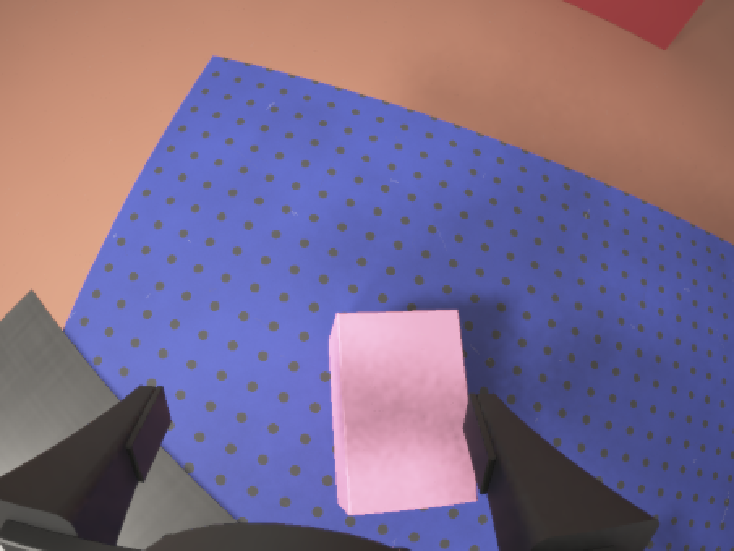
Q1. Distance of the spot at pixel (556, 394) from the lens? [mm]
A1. roughly 245 mm

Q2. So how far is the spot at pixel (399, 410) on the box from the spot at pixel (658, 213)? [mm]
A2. roughly 244 mm

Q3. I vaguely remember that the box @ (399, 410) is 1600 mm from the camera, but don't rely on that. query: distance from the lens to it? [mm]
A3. roughly 182 mm

